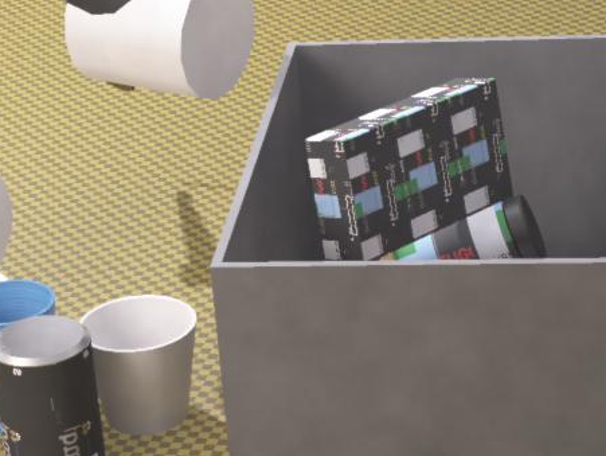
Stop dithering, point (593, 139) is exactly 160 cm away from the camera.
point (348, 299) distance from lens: 132 cm
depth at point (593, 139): 160 cm
